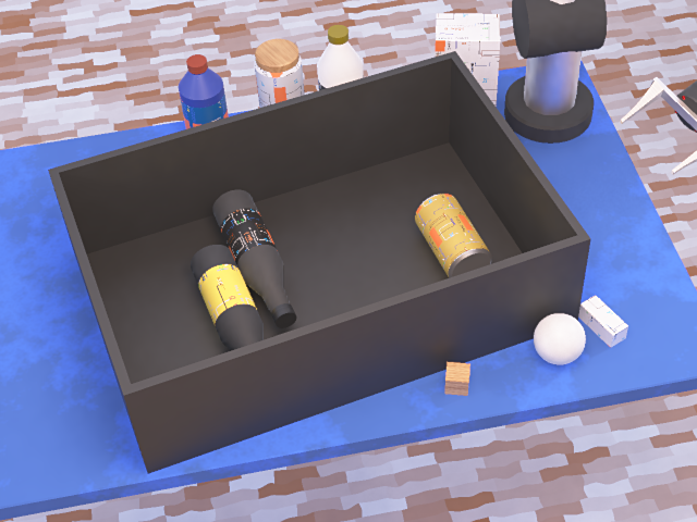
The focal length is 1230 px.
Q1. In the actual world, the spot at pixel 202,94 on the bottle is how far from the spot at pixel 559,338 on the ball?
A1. Approx. 0.65m

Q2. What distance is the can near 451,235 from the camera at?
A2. Approx. 1.69m

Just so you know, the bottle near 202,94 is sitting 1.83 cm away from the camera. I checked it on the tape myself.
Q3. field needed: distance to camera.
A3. I think there's been a mix-up: it looks like 1.83m, not 1.83 cm.

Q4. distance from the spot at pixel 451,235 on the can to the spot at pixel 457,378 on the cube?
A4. Approx. 0.22m

